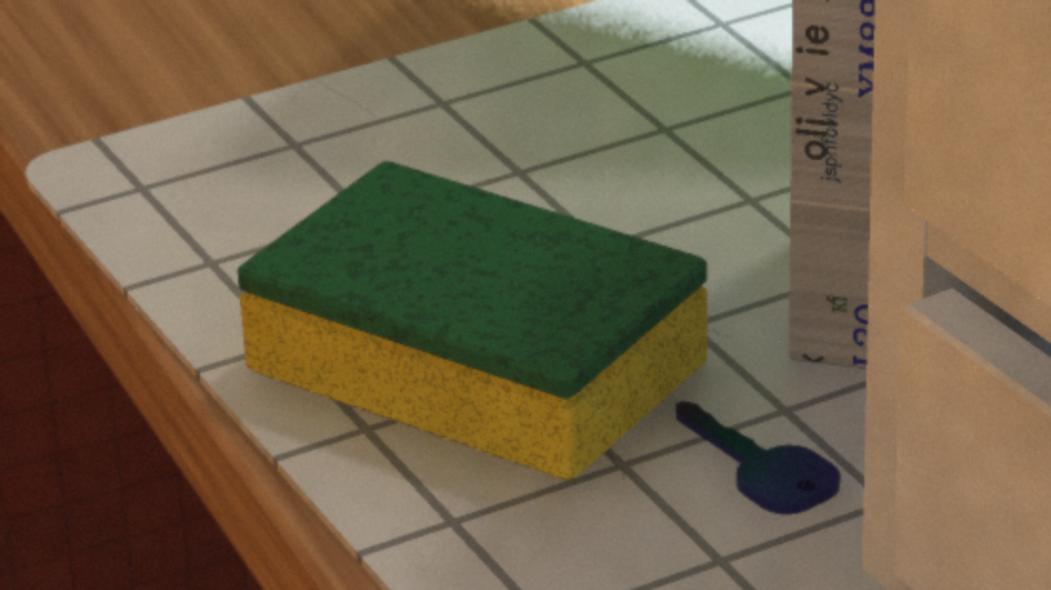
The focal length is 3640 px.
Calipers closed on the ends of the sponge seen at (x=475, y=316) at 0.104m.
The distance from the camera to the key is 0.827m.
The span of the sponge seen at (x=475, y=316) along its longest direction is 0.104m.
